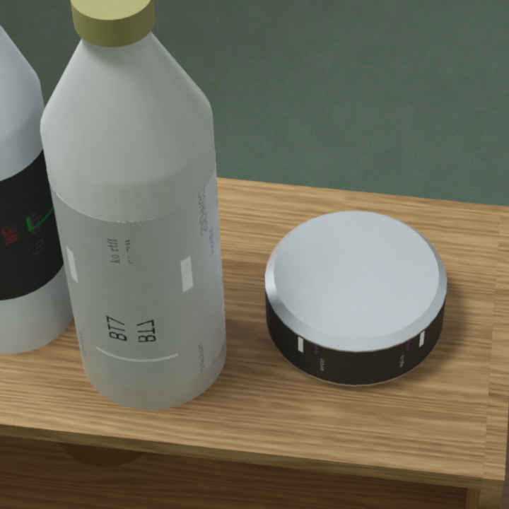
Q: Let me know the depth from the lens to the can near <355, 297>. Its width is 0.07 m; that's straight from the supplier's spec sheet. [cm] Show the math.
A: Physical size = 7.0 cm (given)
Edges: (265, 298), (445, 298)
Size in pixels = 445 - 265 = 180 px
Focal length ≈ 1510 px
Depth = focal length · physical size / size in pixels = 1510 · 7.0 / 180 = 58.7 cm
